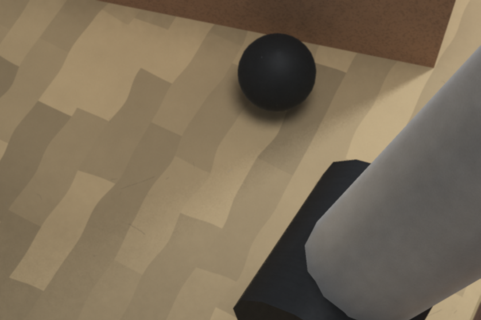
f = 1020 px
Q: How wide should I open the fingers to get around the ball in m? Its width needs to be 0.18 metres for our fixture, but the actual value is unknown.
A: 0.06 metres
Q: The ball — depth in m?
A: 0.72 metres
